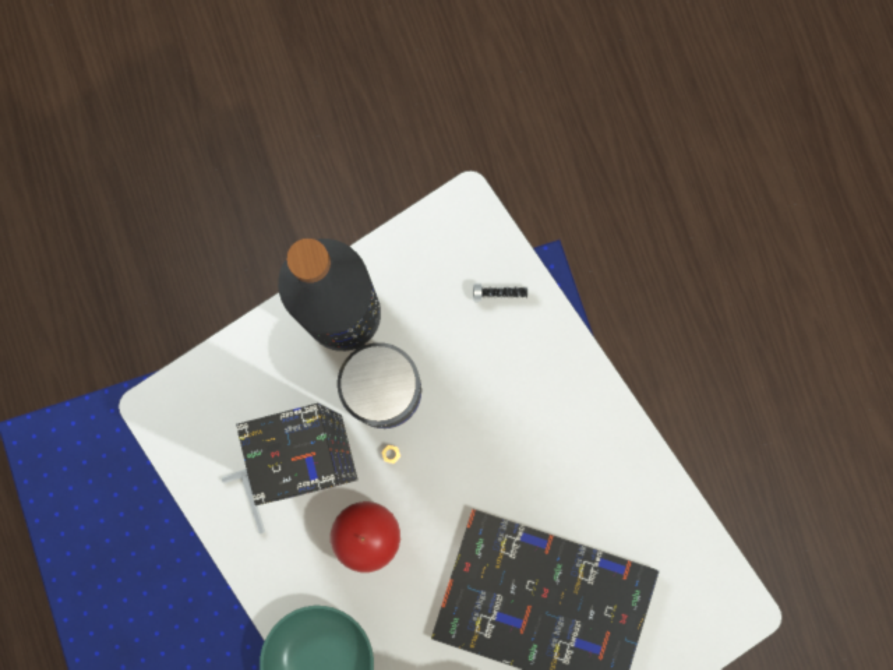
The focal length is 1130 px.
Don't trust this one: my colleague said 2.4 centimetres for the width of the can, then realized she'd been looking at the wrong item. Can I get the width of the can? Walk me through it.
Distance: about 100.5 cm
Opposite edges: (338, 385), (420, 385)
Apparent span = 420 - 338 = 82 px
Real span = distance * apparent span / focal length = 100.5 * 82 / 1130 = 7.3 cm
